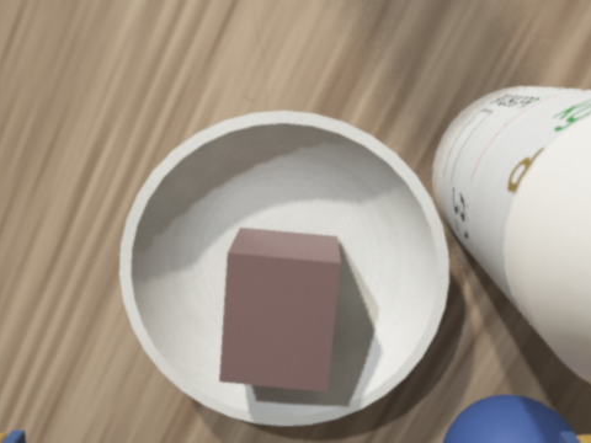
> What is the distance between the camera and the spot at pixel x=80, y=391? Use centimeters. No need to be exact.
20 centimeters
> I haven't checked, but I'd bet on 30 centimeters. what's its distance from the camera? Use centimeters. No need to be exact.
20 centimeters
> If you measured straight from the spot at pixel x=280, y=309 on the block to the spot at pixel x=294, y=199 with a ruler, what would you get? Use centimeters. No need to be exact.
4 centimeters
